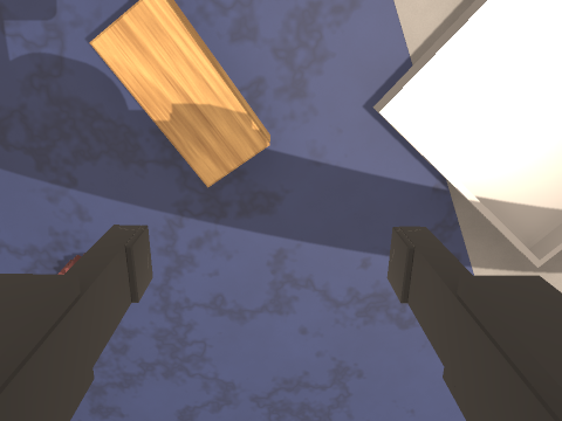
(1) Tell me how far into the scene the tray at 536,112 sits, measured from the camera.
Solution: About 285 mm
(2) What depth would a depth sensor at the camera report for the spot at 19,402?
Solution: About 73 mm
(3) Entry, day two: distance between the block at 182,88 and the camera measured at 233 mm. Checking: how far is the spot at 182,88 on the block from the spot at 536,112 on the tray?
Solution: About 223 mm
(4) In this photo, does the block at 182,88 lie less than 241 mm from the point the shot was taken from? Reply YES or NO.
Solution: YES
